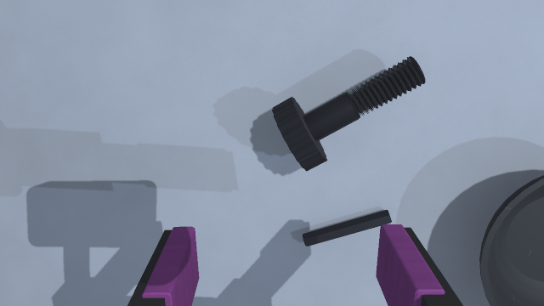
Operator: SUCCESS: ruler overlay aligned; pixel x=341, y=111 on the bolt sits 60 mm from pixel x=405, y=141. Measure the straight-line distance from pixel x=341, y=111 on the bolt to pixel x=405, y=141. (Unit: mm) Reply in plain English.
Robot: 60 mm
